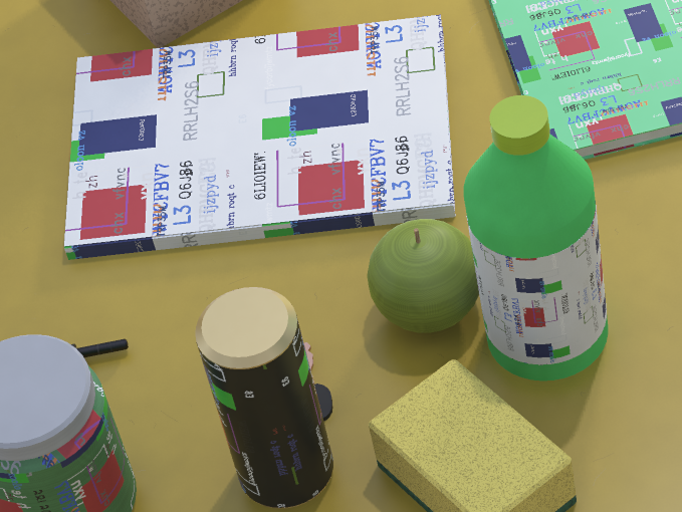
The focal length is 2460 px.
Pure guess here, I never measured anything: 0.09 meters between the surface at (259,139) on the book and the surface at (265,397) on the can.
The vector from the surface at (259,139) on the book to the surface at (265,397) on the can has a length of 0.29 meters.
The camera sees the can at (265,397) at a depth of 1.26 meters.
